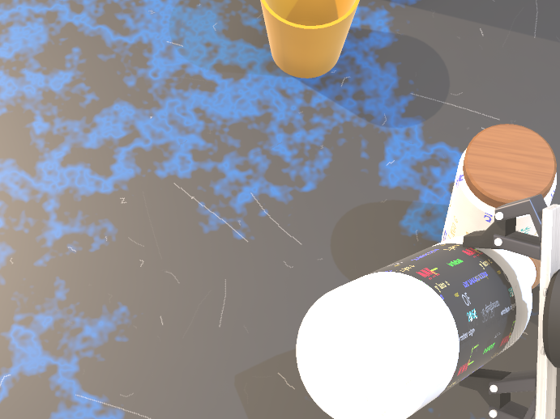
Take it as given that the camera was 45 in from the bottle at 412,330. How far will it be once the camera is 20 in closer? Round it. That would be 25 in.
